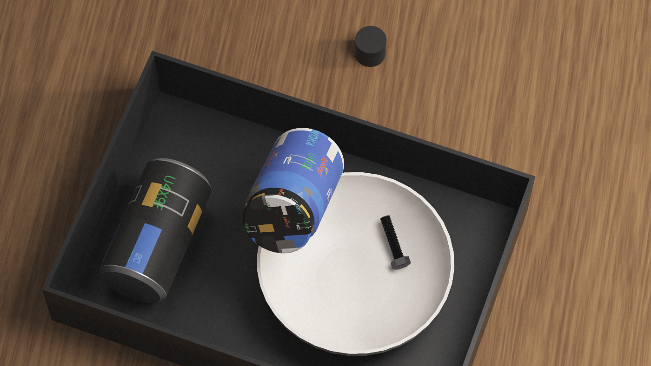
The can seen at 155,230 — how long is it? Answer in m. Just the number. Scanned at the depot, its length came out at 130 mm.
0.13
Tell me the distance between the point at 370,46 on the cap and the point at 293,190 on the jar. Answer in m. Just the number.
0.25
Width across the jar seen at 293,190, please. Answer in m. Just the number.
0.06
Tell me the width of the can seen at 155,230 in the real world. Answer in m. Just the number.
0.06
